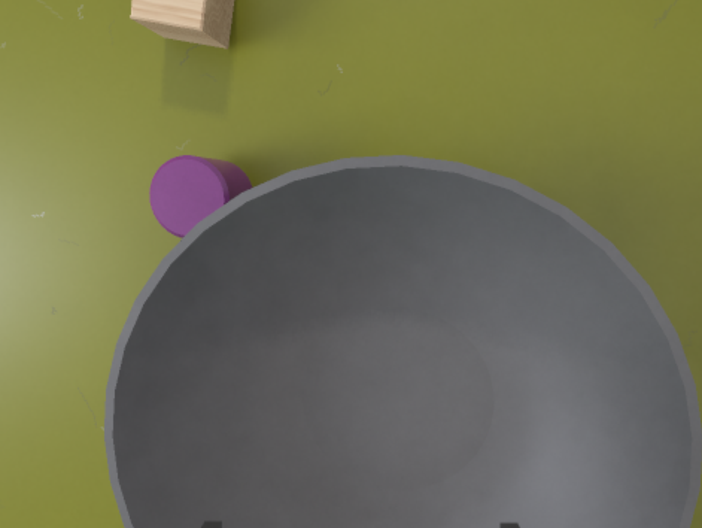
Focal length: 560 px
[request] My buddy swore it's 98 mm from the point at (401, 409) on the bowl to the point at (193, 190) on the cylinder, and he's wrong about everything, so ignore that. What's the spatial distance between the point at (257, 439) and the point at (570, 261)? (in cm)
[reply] about 13.9 cm
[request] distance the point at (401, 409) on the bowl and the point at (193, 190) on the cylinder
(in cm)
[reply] about 11.5 cm
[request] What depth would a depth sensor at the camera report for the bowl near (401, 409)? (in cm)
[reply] about 22.1 cm
